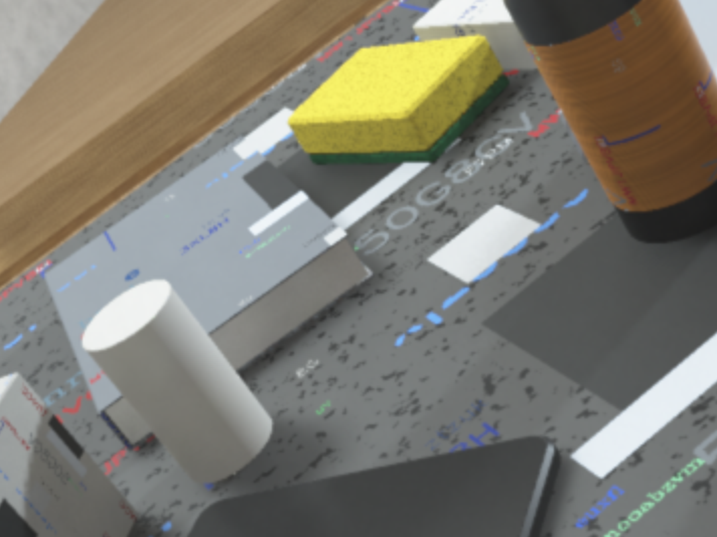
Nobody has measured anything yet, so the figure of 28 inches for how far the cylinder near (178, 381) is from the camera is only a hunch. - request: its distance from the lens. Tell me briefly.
I'd say 21 inches.
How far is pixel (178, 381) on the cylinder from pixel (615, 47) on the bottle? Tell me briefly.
I'd say 7.6 inches.
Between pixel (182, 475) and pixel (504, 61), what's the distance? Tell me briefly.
About 10.6 inches, straight-line.
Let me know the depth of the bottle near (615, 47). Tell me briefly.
The bottle near (615, 47) sits about 18.9 inches away.
